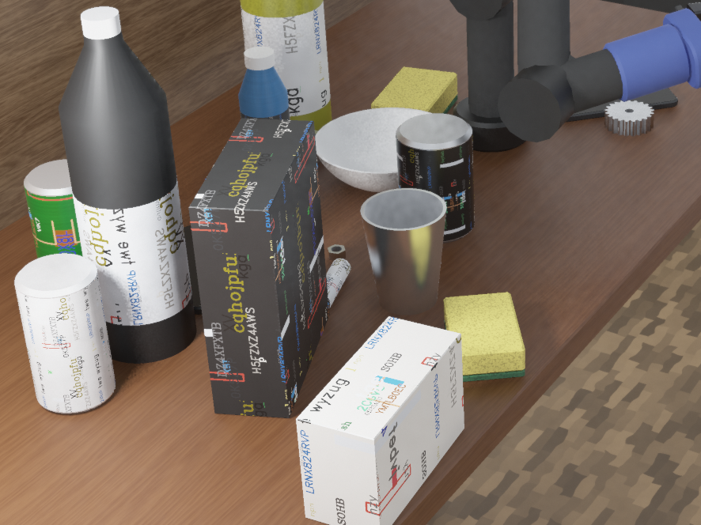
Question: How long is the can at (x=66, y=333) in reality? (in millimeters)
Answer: 134 millimetres

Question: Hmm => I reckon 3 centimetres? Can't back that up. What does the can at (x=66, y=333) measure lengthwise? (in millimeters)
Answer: 134 millimetres

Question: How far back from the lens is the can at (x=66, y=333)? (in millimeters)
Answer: 1295 millimetres

